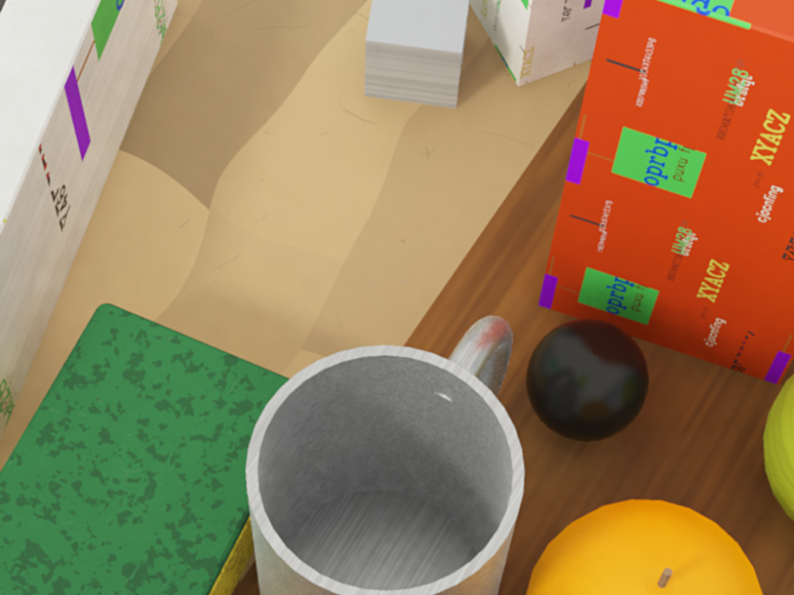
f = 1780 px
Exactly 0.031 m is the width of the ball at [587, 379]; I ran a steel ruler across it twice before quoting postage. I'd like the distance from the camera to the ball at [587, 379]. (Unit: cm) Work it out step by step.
True size ≈ 3.1 cm, as given
Edge pixels: (526, 380), (649, 380)
Size in pixels = 649 − 526 = 123 px
Distance from the camera = focal length × true size / size in pixels = 1780 × 3.1 / 123 = 44.9 cm
